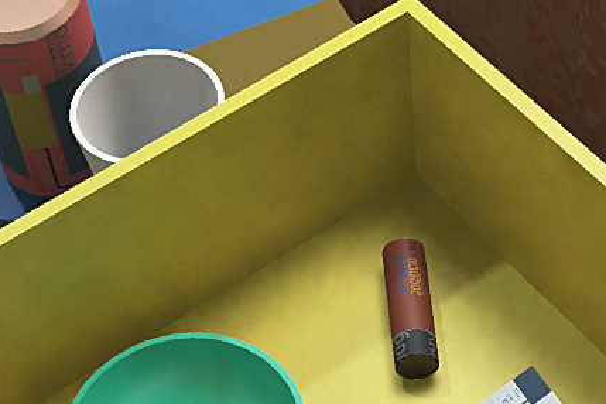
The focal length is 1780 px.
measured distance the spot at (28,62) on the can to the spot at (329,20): 18.3 cm.
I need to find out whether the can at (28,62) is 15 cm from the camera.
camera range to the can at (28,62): 85.9 cm.
